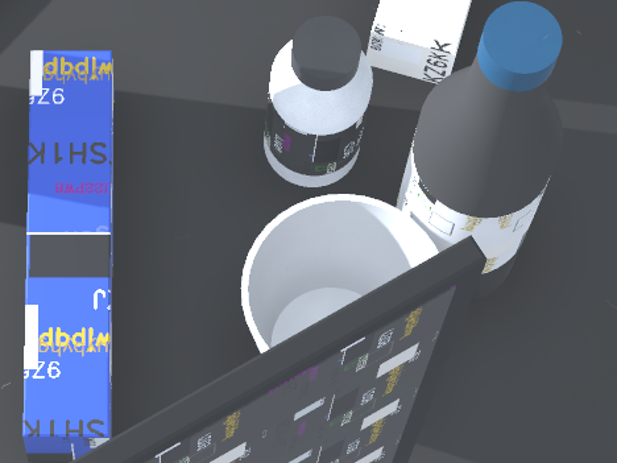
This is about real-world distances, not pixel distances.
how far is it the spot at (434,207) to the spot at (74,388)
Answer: Roughly 17.6cm.
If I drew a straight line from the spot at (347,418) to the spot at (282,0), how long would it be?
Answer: Roughly 48cm.
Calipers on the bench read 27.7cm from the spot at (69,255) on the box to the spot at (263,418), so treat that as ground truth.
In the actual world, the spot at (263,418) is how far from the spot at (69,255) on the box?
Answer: 27.7cm.
